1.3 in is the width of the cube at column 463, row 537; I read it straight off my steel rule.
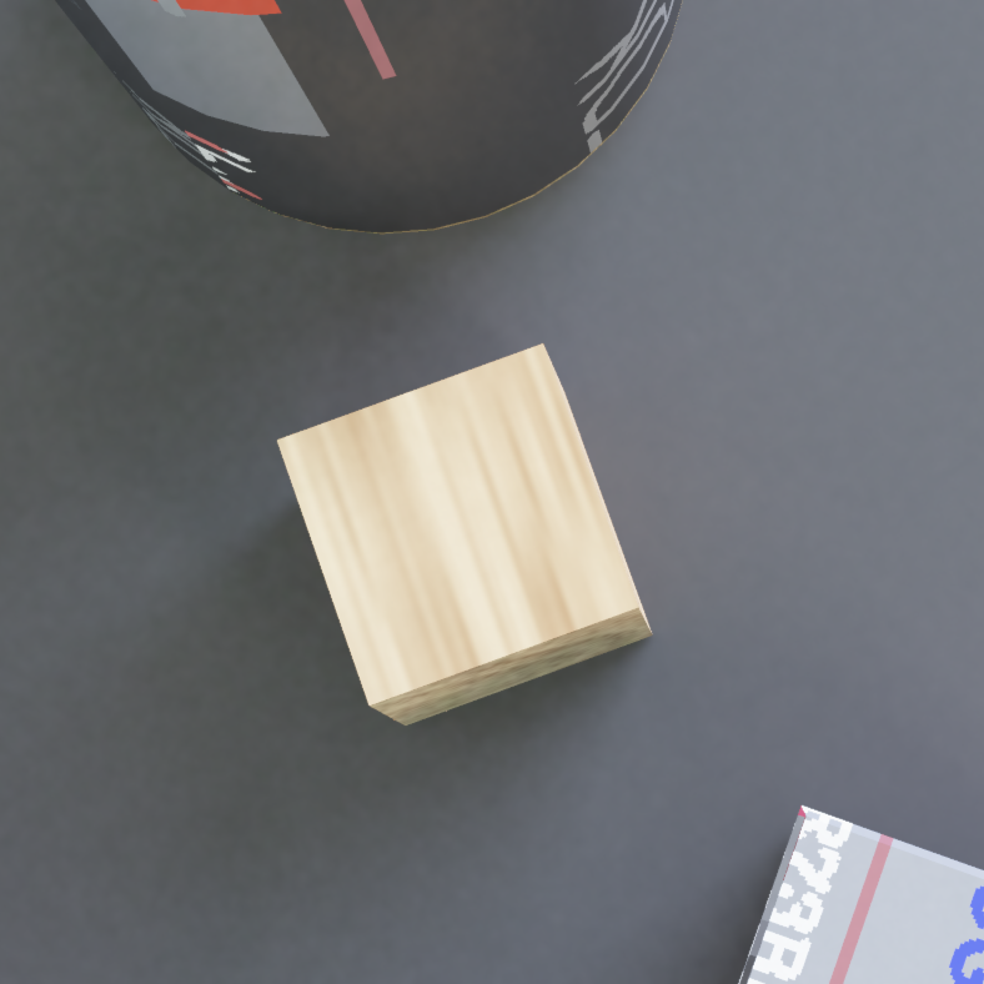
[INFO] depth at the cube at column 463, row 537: 14.3 in
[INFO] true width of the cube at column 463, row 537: 1.3 in
